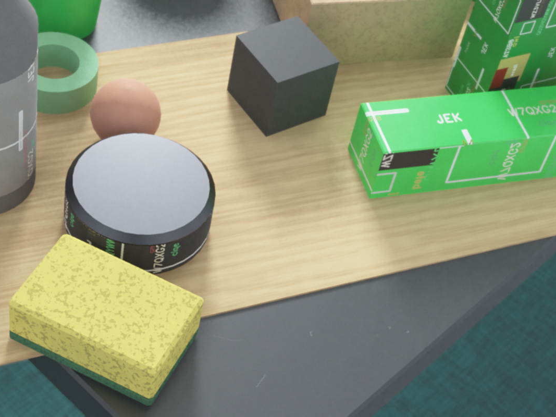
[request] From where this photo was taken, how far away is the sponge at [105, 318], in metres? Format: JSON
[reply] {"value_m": 0.63}
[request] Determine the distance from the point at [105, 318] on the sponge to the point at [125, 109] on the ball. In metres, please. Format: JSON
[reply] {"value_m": 0.149}
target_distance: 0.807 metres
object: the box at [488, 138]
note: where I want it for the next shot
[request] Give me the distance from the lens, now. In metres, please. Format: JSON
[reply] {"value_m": 0.752}
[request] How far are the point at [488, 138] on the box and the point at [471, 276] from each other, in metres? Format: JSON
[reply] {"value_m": 0.087}
